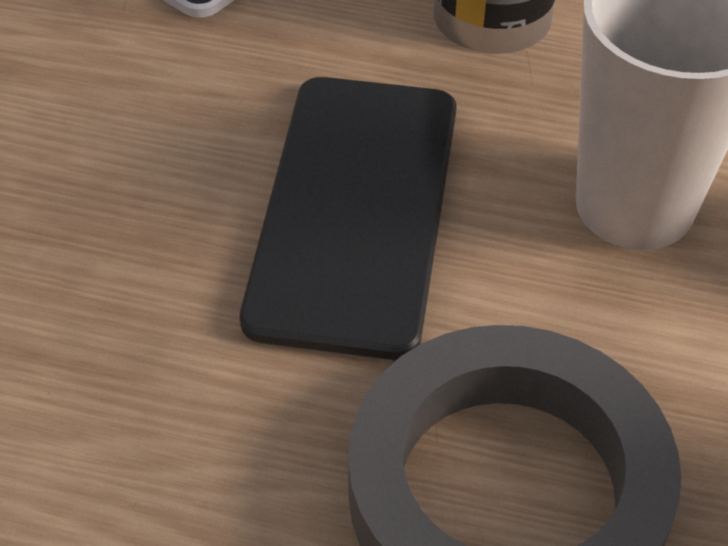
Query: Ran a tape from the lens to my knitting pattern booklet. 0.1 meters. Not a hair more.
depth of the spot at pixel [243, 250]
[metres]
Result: 0.545 meters.
